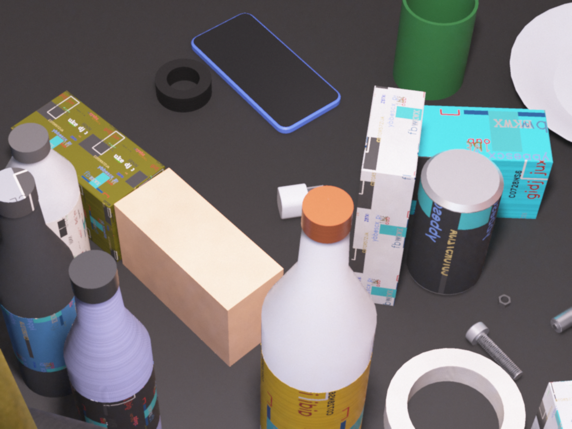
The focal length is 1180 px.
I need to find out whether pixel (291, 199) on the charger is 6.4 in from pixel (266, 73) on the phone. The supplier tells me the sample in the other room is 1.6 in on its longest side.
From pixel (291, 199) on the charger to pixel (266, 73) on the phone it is 7 in.
